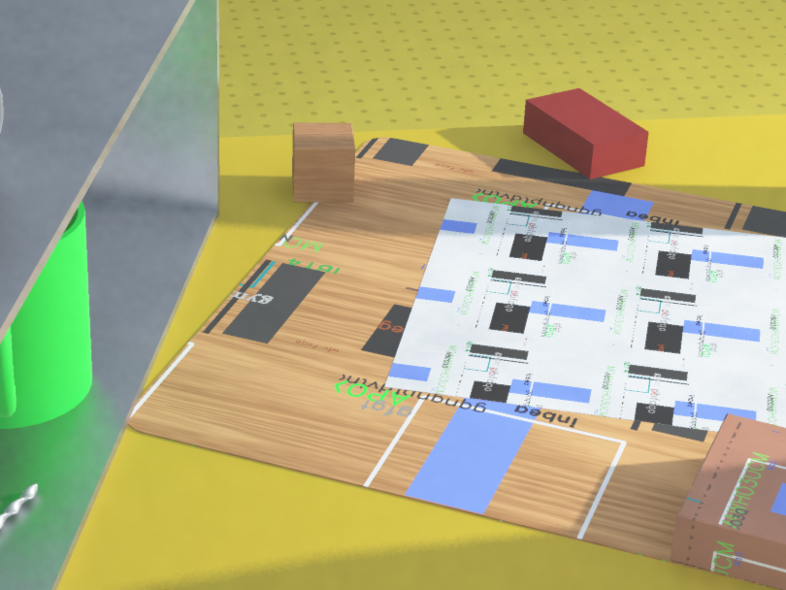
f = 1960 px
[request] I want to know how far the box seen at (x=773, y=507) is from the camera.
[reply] Roughly 84.4 centimetres.
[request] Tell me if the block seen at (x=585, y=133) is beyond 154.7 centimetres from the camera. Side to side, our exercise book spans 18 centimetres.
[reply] No
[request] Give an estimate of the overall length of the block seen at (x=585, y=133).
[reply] Around 8 centimetres long.
